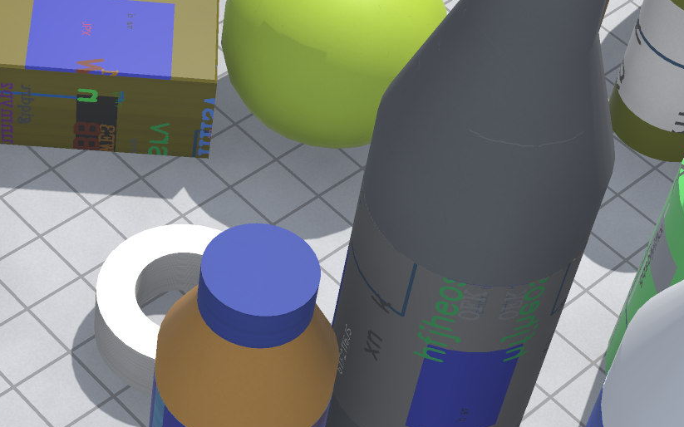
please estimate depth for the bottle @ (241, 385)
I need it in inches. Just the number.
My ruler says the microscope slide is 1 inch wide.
17.2
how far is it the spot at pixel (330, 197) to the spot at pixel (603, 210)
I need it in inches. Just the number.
3.8
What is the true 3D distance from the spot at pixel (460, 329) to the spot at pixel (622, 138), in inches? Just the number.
8.4
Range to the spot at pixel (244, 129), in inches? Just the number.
24.2
